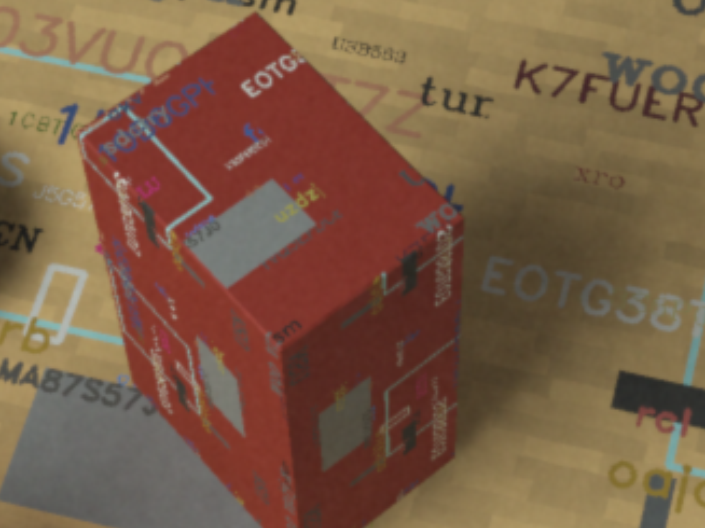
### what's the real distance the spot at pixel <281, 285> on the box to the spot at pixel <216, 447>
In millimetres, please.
134 mm

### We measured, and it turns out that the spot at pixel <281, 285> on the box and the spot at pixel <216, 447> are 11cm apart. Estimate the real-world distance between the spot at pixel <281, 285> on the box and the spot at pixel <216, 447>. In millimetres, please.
110 mm

